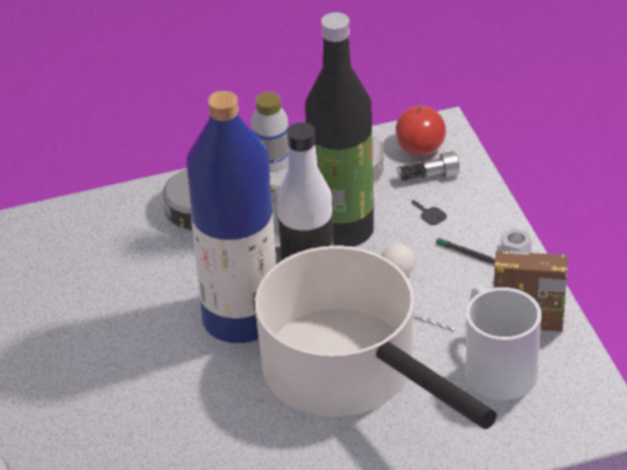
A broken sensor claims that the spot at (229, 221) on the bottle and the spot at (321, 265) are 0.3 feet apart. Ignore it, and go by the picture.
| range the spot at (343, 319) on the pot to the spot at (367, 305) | 0.1 feet |
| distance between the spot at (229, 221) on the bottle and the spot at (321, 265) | 0.5 feet |
